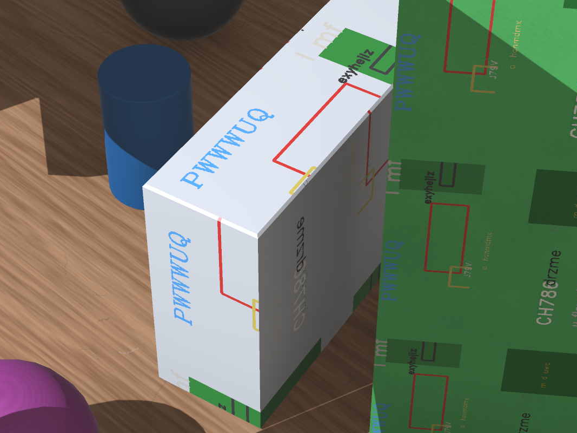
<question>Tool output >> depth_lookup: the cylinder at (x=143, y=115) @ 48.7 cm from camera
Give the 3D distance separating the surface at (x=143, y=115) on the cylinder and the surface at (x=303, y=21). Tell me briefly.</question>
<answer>I get 12.6 cm.</answer>
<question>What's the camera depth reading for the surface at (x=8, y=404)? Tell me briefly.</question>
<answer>That's 39.3 cm.</answer>
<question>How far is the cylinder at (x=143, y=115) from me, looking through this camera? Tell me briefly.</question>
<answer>That's 48.7 cm.</answer>
